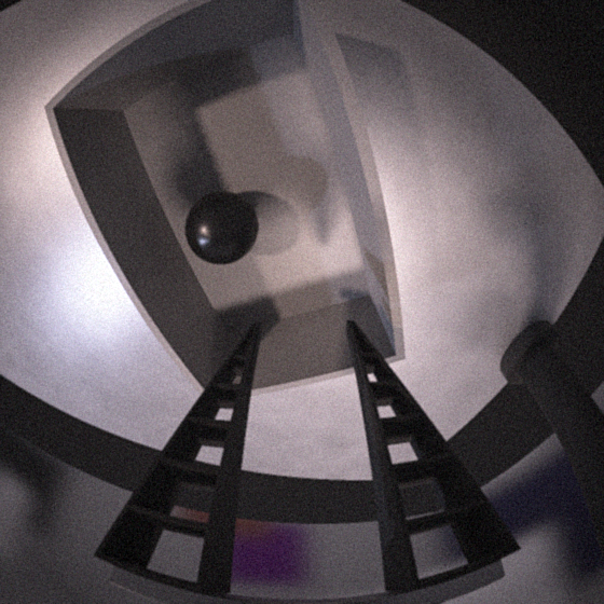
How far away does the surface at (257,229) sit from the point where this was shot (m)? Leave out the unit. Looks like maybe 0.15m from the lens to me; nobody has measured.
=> 0.144
